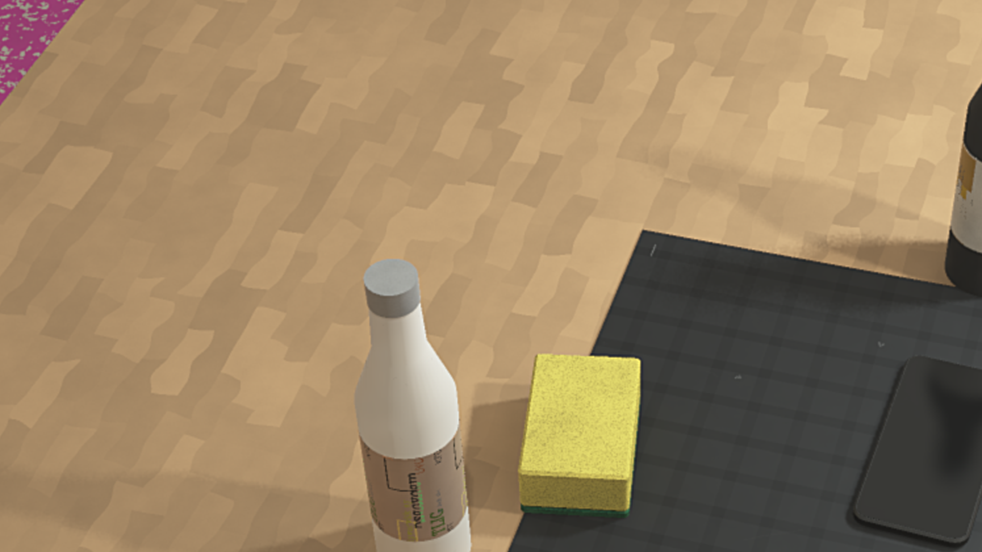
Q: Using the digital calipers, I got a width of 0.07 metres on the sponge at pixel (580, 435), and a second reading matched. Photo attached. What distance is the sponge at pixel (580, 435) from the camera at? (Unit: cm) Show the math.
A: Actual span ≈ 7.0 cm (from the question)
Endpoints: (524, 430), (636, 440)
Span in the image = √((636 - 524)² + (440 - 430)²) = 112 px
Focal length ≈ 2090 px
Distance from the camera = focal length × actual span / span in the image = 2090 × 7.0 / 112 = 130.6 cm
